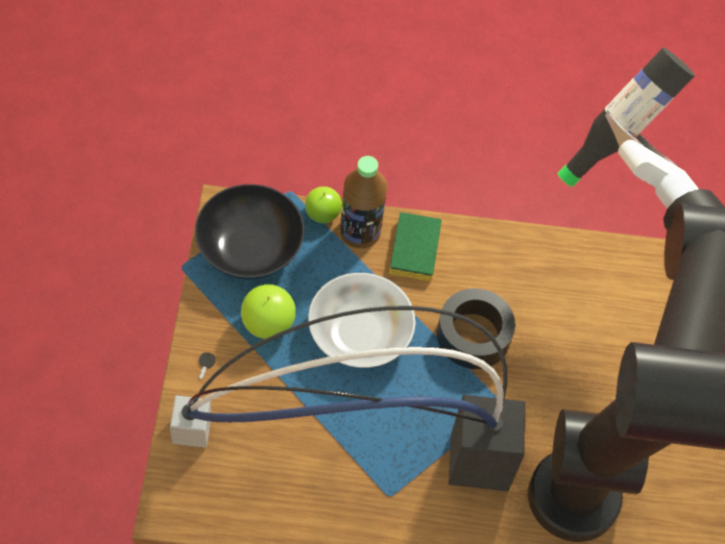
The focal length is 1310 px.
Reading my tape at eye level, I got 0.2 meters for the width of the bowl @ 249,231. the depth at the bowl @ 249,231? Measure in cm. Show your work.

Real size ≈ 20.0 cm (your figure)
Endpoints: (213, 266), (285, 195)
Size in pixels = √((285 − 213)² + (266 − 195)²) = 101 px
Depth = focal length × real size ÷ size in pixels = 1310 × 20.0 ÷ 101 = 259.4 cm
